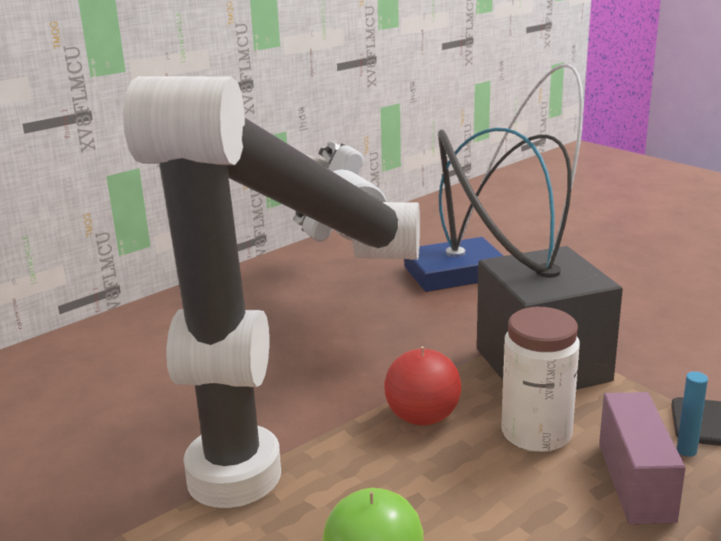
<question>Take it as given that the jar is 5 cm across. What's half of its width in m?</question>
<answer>0.025 metres</answer>
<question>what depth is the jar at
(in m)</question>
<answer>0.563 metres</answer>
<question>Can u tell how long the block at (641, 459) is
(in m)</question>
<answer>0.09 metres</answer>
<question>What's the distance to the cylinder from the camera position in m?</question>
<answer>0.572 metres</answer>
